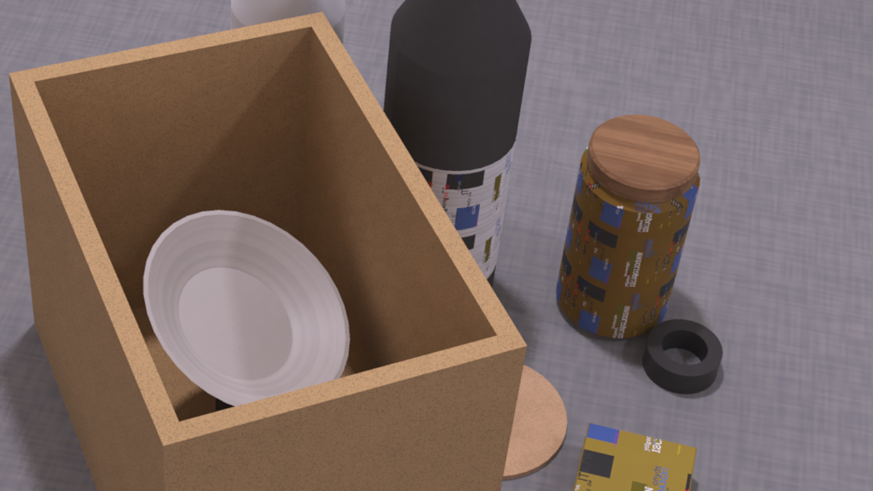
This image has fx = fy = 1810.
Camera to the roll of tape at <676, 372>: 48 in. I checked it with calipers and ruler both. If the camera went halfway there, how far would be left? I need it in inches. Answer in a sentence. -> That would be 24 in.
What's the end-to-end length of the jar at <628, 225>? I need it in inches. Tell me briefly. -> 6.2 in.
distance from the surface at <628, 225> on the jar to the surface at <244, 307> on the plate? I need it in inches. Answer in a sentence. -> I get 10.1 in.
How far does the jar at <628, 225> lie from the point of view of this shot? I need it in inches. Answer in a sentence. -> It's 46.4 in away.
